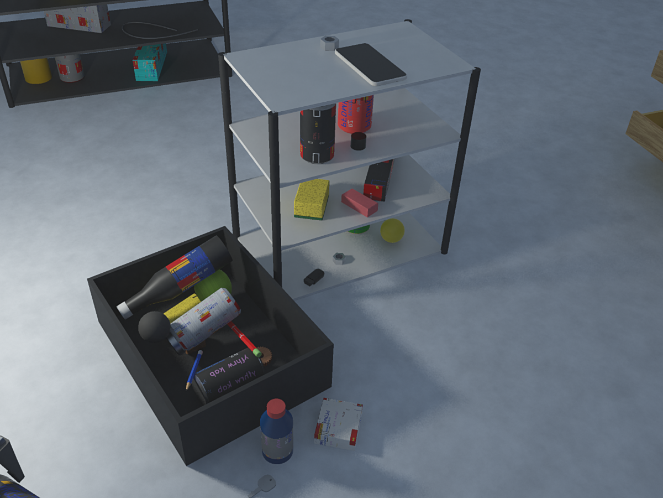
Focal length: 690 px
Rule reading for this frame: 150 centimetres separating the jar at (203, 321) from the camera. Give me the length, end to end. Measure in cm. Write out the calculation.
Distance from the camera ≈ 150.0 cm, as given
Opposite edges: (170, 344), (233, 299)
Apparent span = √((233 − 170)² + (344 − 299)²) = 77 px
True span = distance from the camera × apparent span / focal length = 150.0 × 77 / 690 = 16.7 cm
